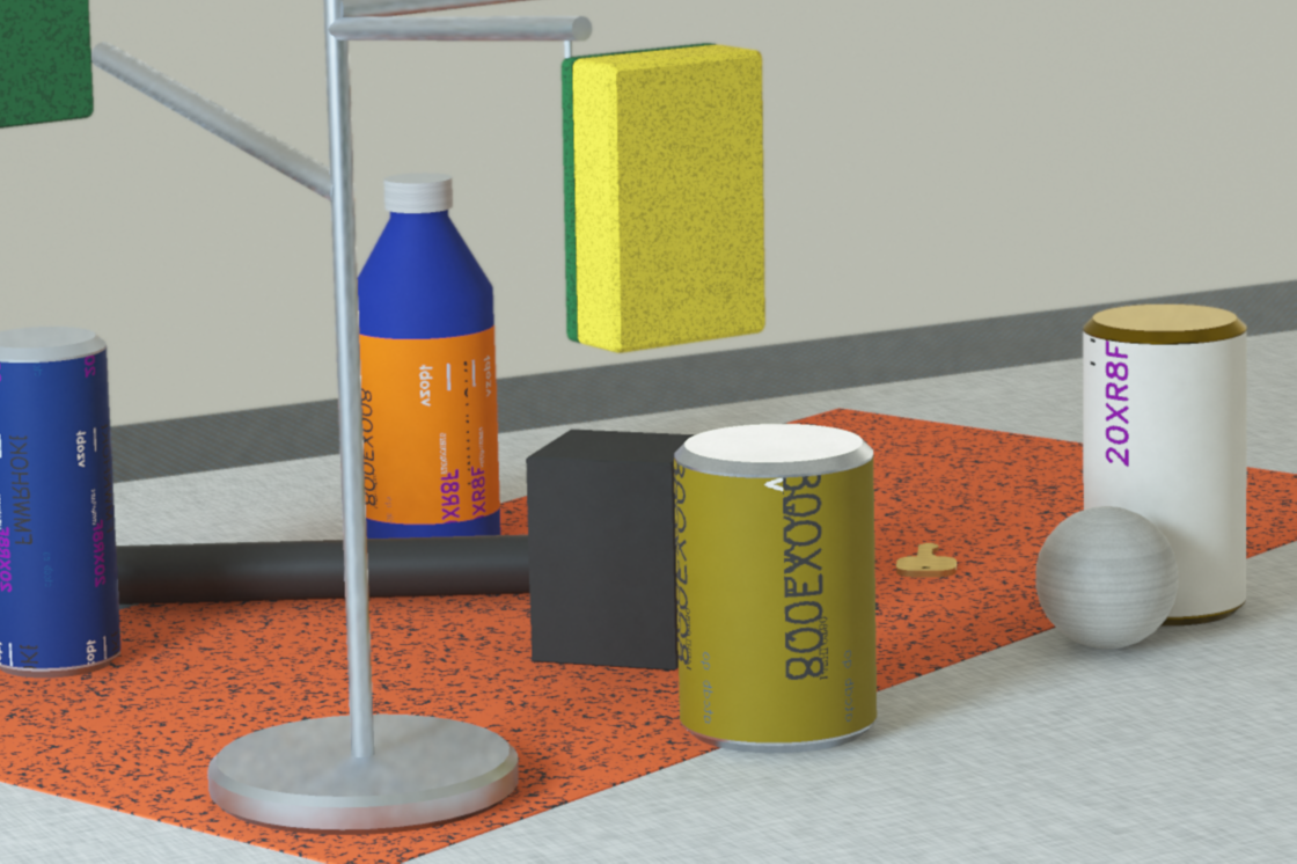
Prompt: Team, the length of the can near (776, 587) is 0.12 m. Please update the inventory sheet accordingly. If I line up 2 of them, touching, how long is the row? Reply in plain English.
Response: That comes to 0.24 m.

